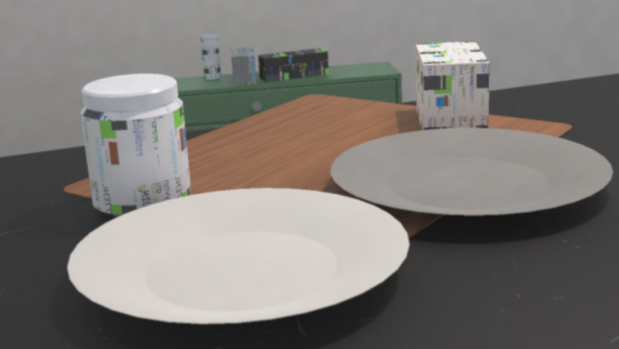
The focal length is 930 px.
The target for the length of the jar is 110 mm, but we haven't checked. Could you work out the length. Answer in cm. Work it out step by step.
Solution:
Depth ≈ 76.8 cm
Edges: (127, 74), (144, 206)
Apparent span = sqrt((144 - 127)^2 + (206 - 74)^2) = 133 px
Actual span = depth * apparent span / focal length = 76.8 * 133 / 930 = 11.0 cm
